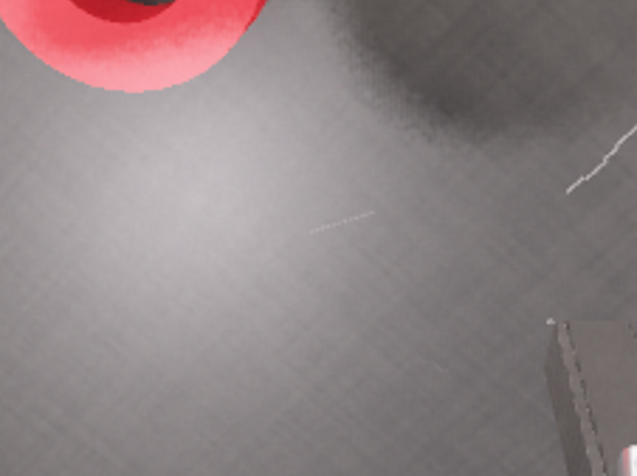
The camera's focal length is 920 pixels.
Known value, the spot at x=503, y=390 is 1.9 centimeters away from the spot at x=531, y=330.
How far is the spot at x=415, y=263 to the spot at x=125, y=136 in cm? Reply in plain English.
In the real scene, the spot at x=415, y=263 and the spot at x=125, y=136 are separated by 7.8 centimeters, point to point.

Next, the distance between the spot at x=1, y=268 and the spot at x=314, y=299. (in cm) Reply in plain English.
The distance from the spot at x=1, y=268 to the spot at x=314, y=299 is 8.4 centimeters.

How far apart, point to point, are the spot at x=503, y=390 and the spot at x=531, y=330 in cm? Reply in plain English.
In the real scene, the spot at x=503, y=390 and the spot at x=531, y=330 are separated by 1.9 centimeters, point to point.

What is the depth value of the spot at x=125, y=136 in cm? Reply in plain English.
The spot at x=125, y=136 is at a depth of 22.4 centimeters.

